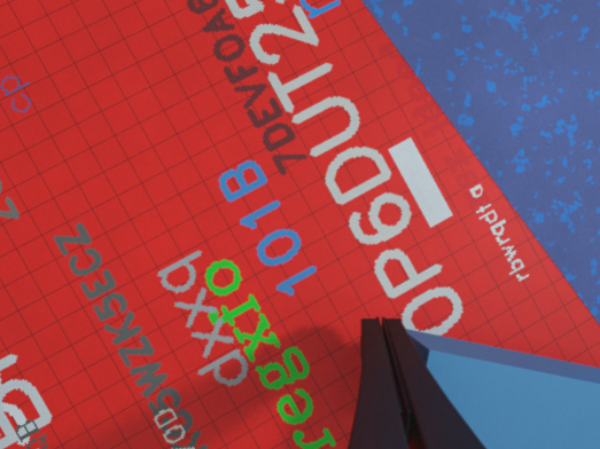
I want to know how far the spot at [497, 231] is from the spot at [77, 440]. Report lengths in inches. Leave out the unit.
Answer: 5.7
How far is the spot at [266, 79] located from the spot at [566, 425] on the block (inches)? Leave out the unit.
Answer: 5.1
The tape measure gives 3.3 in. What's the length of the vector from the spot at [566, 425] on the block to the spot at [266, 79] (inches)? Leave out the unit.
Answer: 3.3
